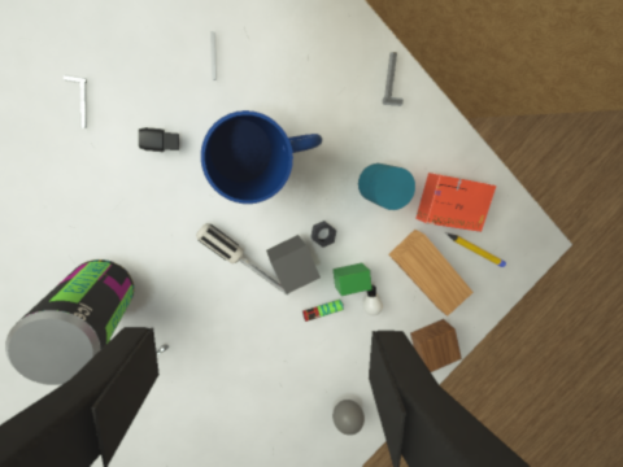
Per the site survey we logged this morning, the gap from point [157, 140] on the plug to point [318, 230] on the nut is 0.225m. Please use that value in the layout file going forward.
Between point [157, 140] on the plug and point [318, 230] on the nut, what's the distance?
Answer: 0.225m.
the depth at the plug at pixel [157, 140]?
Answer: ~0.391m.
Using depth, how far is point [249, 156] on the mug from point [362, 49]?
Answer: ~0.19m.
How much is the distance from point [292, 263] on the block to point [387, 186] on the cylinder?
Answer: ~0.15m.
